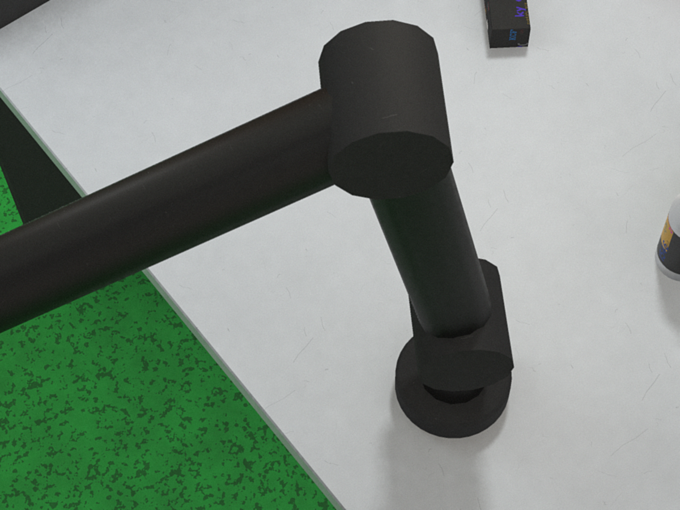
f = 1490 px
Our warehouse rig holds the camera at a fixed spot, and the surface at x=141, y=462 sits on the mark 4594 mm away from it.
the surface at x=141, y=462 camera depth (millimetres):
4594
